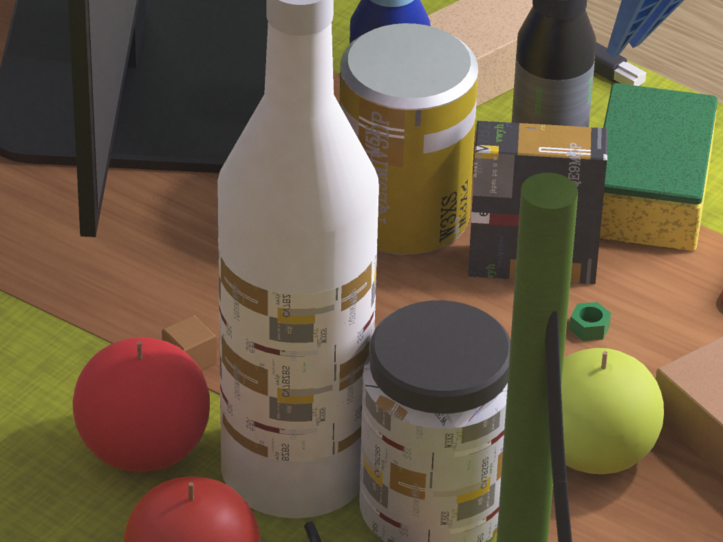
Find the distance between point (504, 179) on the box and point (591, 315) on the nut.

Roughly 0.3 feet.

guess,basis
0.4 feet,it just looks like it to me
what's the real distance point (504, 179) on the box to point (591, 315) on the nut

Roughly 0.3 feet.

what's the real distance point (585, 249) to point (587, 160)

Roughly 0.2 feet.

